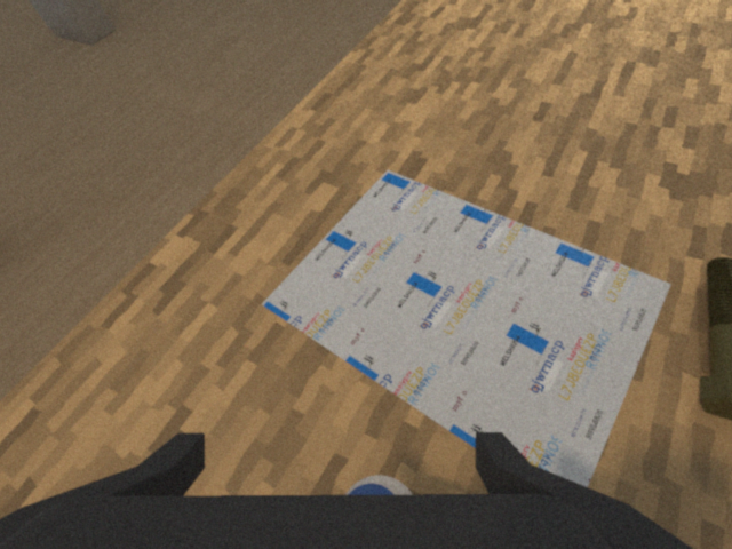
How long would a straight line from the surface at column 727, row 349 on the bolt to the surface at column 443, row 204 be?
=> 26.1 centimetres
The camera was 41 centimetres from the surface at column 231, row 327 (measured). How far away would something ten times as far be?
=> 410 centimetres
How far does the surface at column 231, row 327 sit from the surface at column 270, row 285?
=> 5.8 centimetres
